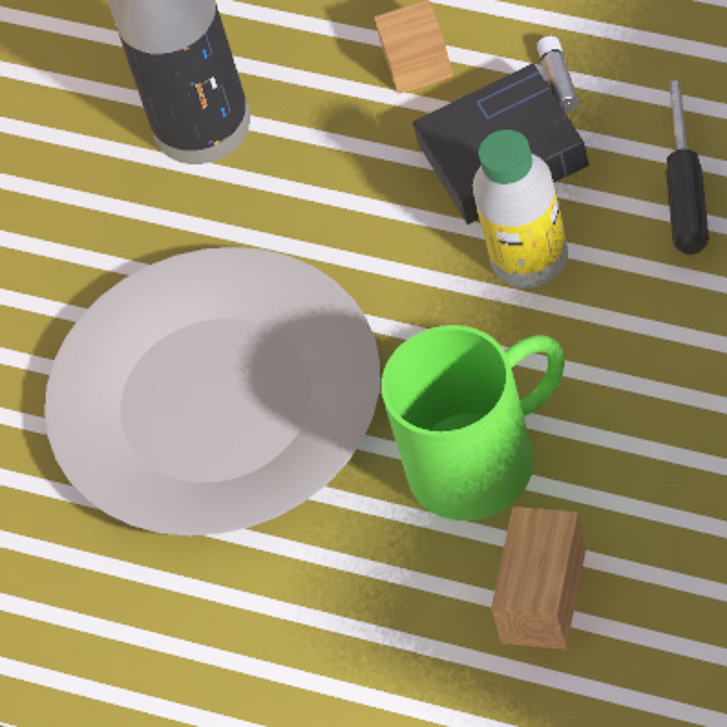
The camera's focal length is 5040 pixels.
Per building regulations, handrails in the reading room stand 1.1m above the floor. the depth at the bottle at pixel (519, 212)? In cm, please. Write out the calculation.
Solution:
Actual span ≈ 4.5 cm
Opposite edges: (481, 217), (556, 199)
Span in pixels = √((556 − 481)² + (217 − 199)²) = 77 px
Depth = focal length × actual span ÷ span in pixels = 5040 × 4.5 ÷ 77 = 294.5 cm
